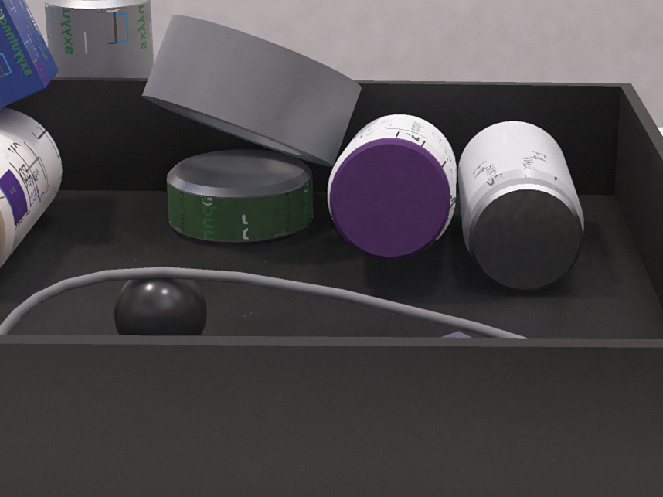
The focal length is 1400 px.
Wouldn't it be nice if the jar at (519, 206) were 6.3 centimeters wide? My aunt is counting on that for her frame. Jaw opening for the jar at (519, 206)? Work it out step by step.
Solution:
Depth ≈ 73.8 cm
Edges: (461, 211), (578, 200)
Span in the image = √((578 - 461)² + (211 - 200)²) = 118 px
Actual span = depth · span in the image / focal length = 73.8 · 118 / 1400 = 6.2 cm
